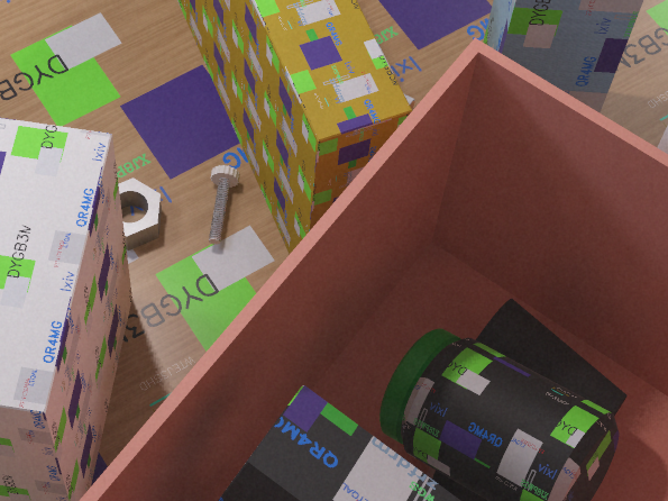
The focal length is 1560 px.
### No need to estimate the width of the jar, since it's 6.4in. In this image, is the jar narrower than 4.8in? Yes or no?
No

